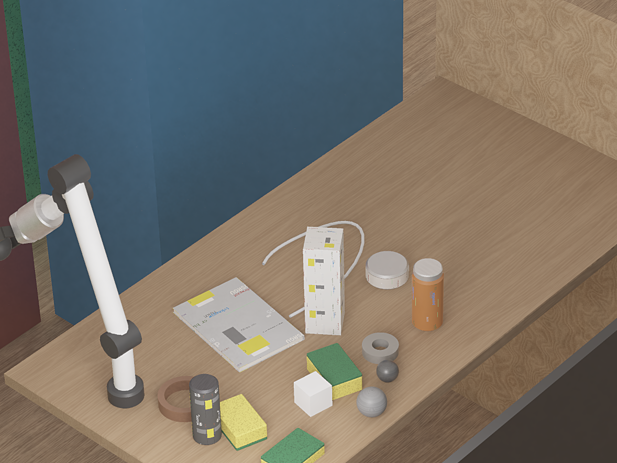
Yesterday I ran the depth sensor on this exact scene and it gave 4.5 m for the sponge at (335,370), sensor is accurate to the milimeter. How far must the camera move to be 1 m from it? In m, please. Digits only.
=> 3.5
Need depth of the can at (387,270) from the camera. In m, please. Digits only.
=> 4.73
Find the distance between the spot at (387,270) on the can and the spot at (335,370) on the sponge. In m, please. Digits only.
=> 0.31
